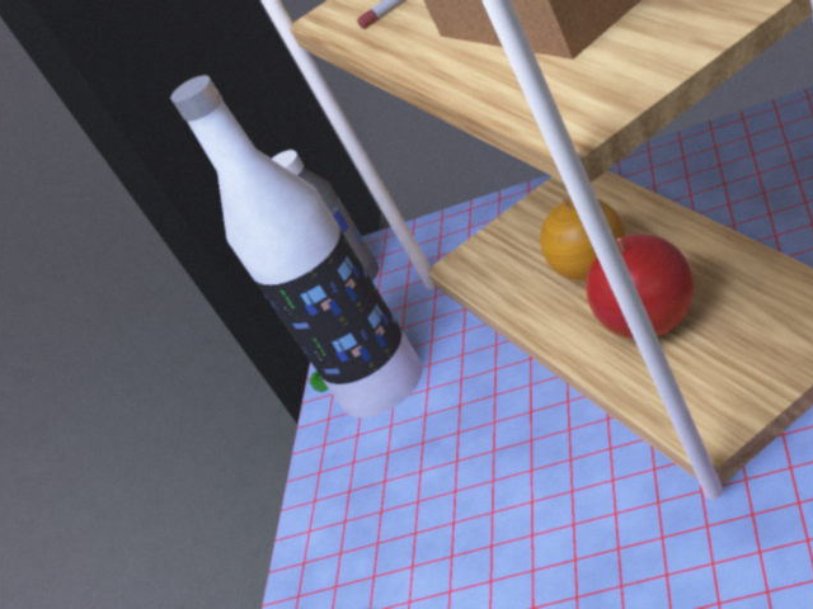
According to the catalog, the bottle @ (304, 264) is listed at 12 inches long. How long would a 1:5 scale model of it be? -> 2.4 inches
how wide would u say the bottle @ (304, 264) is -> 2.9 inches
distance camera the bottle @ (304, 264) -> 35.2 inches
